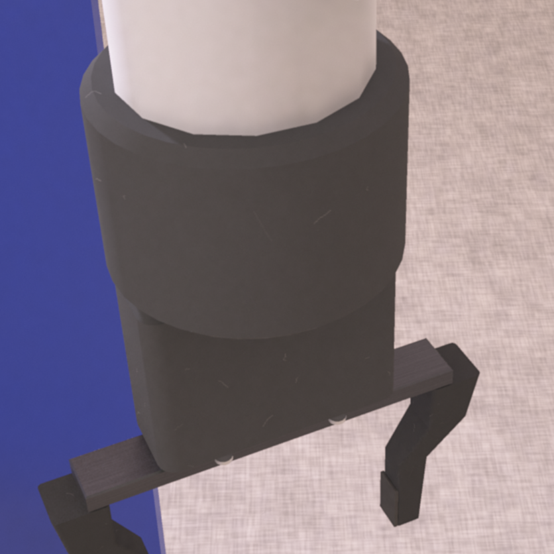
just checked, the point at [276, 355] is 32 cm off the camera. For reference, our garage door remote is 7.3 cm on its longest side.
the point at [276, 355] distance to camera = 32 cm
